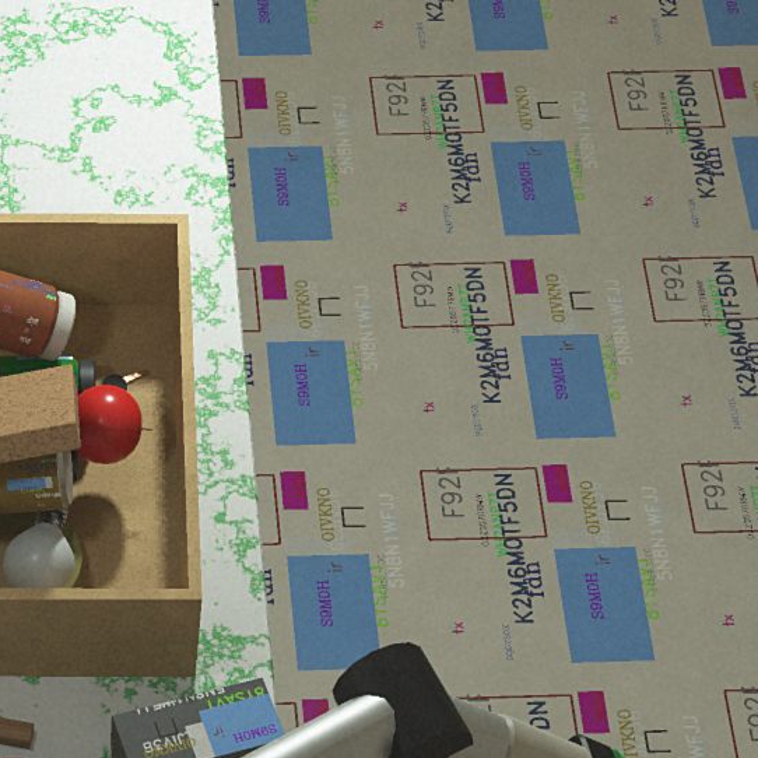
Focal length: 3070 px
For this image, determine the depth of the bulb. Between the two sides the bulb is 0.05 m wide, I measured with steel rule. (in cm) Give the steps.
True span = 5.0 cm, as given
Opposite edges: (7, 548), (70, 548)
Span in pixels = 70 − 7 = 63 px
Distance from the camera = focal length × true span / span in pixels = 3070 × 5.0 / 63 = 243.7 cm
